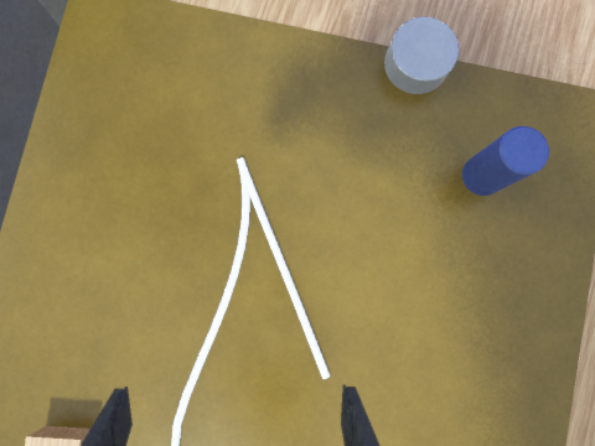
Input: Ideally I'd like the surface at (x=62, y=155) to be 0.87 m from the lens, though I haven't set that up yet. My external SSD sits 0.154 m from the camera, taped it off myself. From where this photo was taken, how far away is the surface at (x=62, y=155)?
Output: Roughly 0.41 m.
